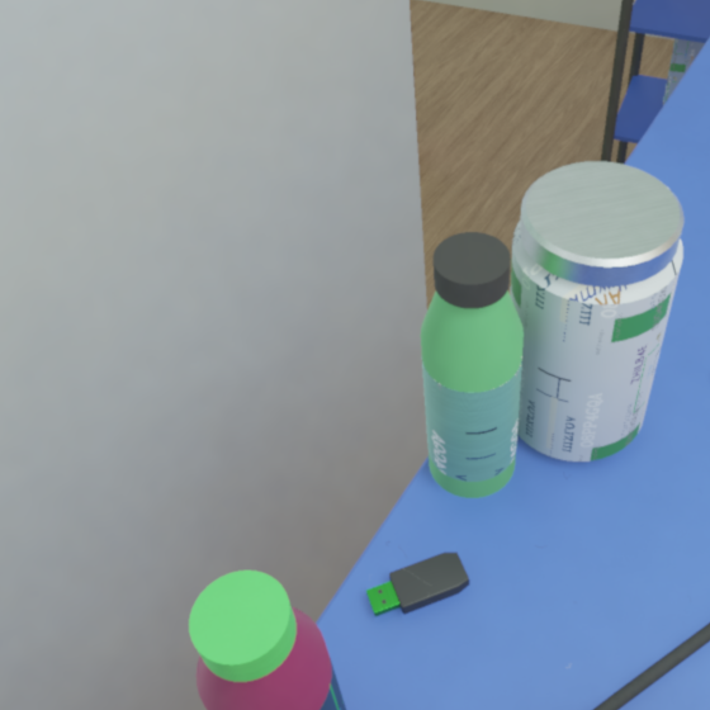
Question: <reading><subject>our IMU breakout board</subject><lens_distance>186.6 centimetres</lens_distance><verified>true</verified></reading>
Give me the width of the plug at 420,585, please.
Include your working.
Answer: Distance from the camera ≈ 39.2 cm
Edge pixels: (410, 566), (425, 606)
Apparent size = √((425 - 410)² + (606 - 566)²) = 43 px
Focal length ≈ 880 px
Physical size = distance from the camera × apparent size / focal length = 39.2 × 43 / 880 = 1.9 cm
